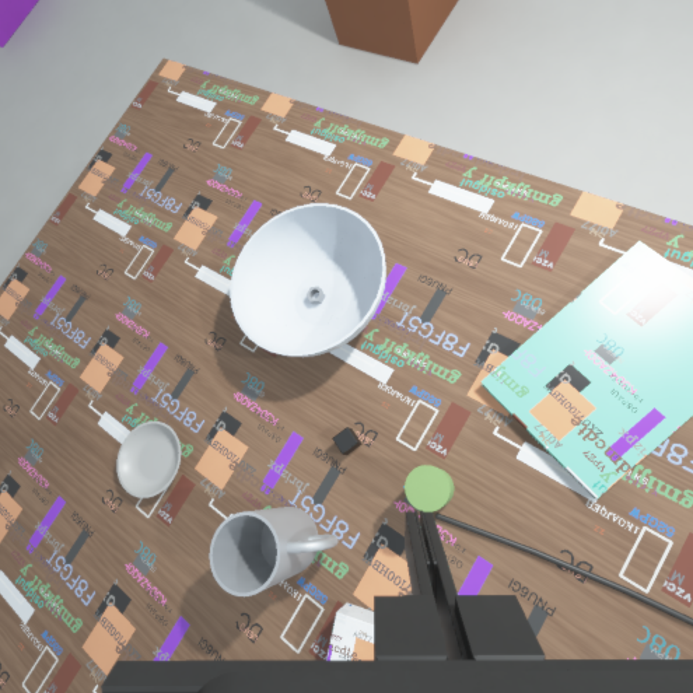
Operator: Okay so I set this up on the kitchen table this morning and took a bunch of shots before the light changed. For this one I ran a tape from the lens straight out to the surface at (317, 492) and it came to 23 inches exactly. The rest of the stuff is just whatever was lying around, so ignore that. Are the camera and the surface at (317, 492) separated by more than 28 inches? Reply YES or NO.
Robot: NO
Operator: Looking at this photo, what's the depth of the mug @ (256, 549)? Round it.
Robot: 22 inches
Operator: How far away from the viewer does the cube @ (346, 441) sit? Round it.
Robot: 22 inches
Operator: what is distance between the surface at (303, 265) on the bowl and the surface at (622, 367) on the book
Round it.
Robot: 18 inches
